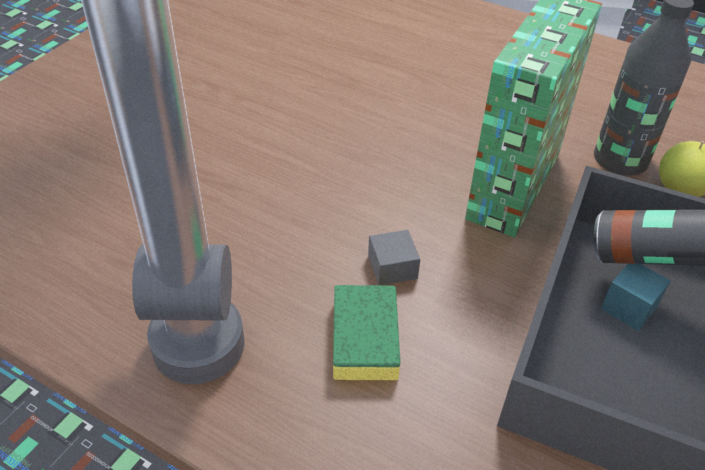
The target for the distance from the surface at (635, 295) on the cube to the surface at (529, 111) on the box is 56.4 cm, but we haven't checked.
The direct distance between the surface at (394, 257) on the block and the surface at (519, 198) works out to 15.1 cm.
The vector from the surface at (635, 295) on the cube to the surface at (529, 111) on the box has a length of 20.5 cm.
